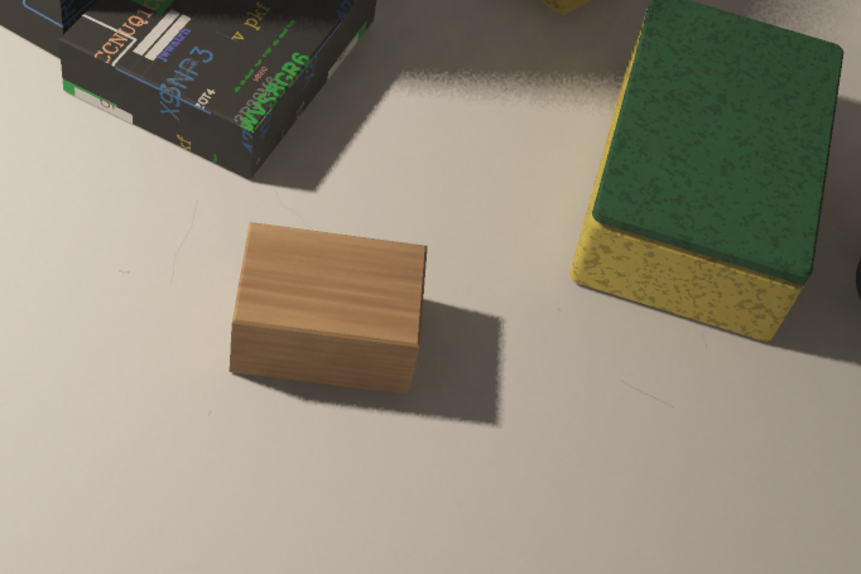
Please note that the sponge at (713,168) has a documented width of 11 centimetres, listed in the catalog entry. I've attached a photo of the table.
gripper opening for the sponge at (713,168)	11 centimetres.
